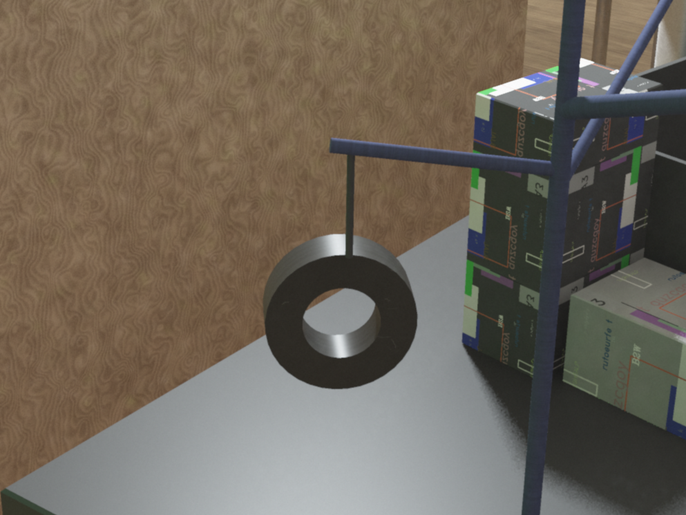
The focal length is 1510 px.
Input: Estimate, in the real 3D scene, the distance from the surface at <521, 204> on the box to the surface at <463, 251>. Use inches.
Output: 7.6 in
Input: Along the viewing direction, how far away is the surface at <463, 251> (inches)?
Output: 41.4 in
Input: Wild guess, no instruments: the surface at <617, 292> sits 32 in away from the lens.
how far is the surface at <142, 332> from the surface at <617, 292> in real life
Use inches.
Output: 18.9 in
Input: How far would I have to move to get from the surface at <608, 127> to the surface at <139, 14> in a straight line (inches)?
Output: 16.3 in
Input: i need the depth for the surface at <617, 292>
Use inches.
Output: 34.3 in
